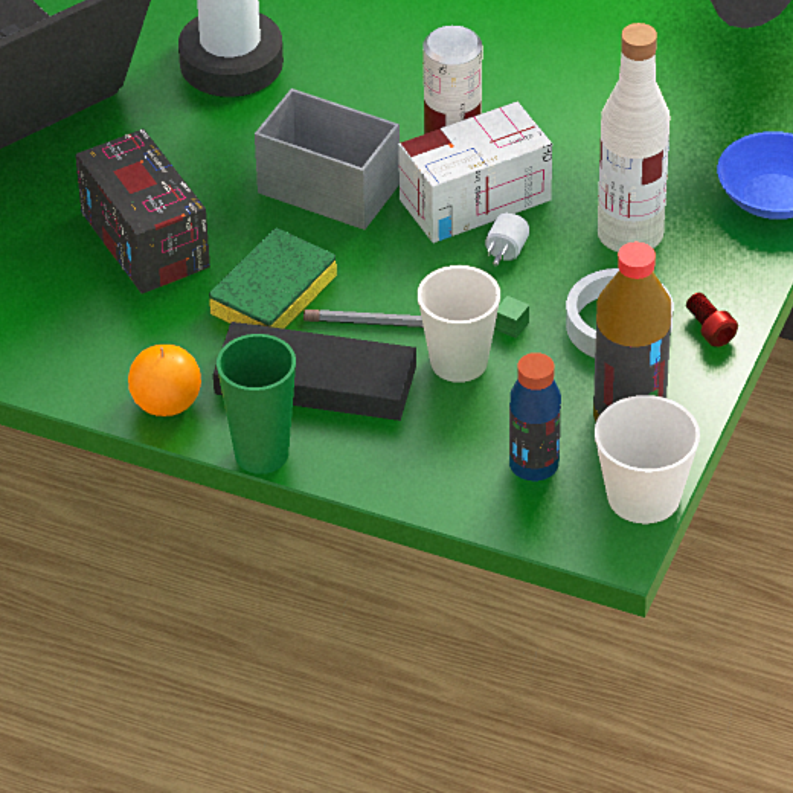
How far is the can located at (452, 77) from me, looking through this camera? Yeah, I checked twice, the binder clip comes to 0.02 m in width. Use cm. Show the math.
Actual size ≈ 5.1 cm
Endpoints: (424, 80), (481, 80)
Size in the image = 481 - 424 = 57 px
Focal length ≈ 3500 px
Distance from the camera = focal length × actual size / size in the image = 3500 × 5.1 / 57 = 313.2 cm
